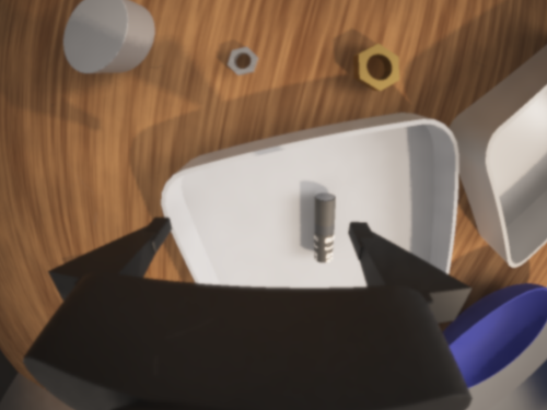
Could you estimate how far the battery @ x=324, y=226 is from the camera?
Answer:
0.179 meters.
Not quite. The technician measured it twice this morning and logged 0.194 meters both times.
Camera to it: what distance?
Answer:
0.194 meters.
